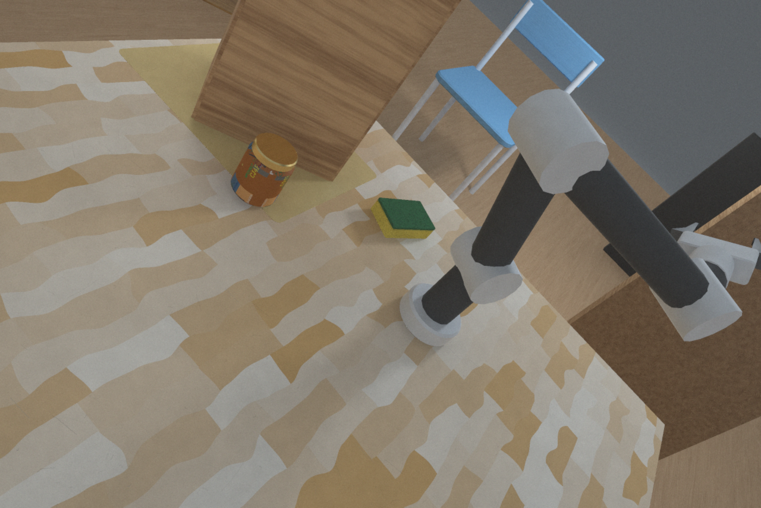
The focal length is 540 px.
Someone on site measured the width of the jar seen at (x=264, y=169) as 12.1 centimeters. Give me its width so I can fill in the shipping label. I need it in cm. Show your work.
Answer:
Actual span = 12.1 cm (given)
So the width is 12.1 cm.
